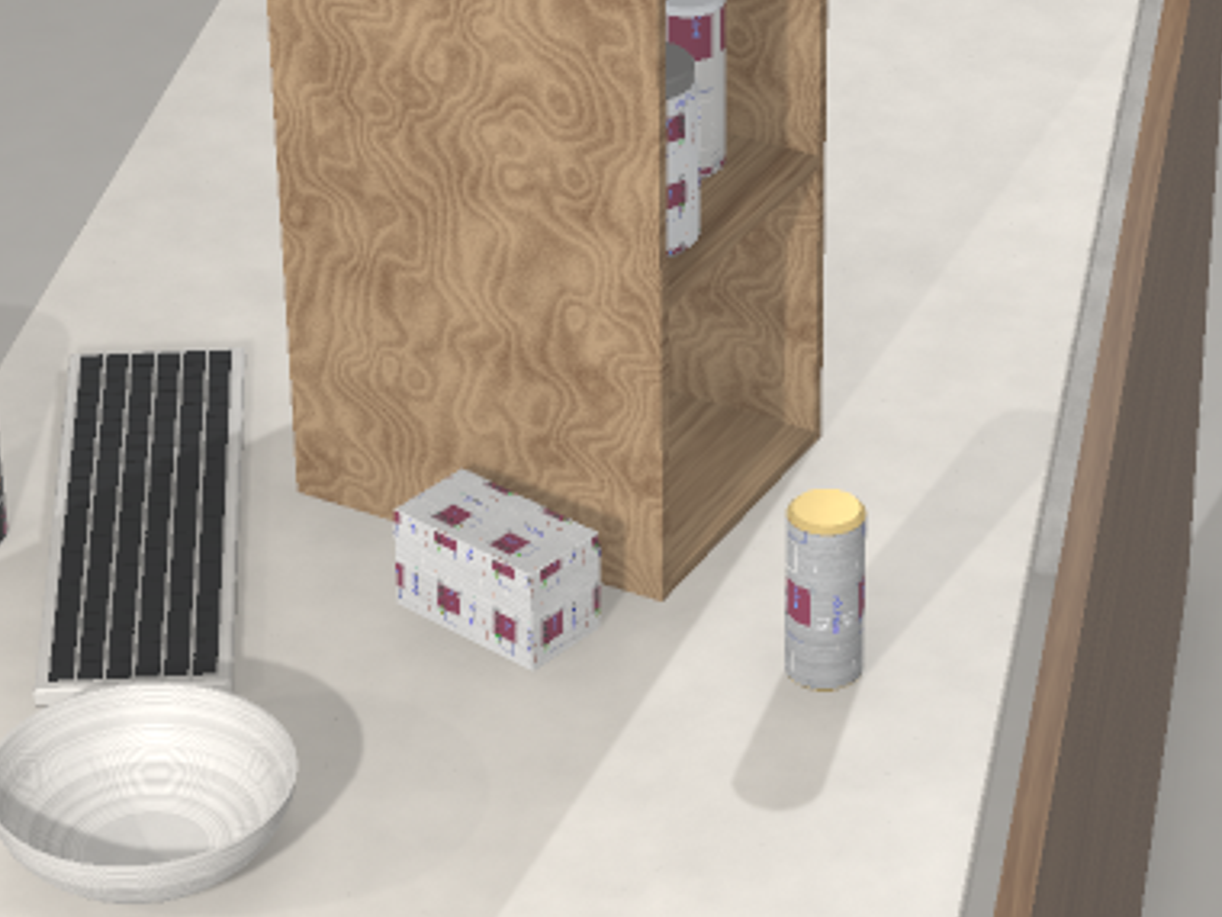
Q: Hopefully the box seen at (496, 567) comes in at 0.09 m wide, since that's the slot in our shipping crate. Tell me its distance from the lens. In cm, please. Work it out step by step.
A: Actual span ≈ 10.3 cm
Edges: (462, 636), (530, 500)
Span in pixels = √((530 − 462)² + (636 − 500)²) = 152 px
Focal length ≈ 4320 px
Depth = focal length × actual span / span in pixels = 4320 × 10.3 / 152 = 292.7 cm
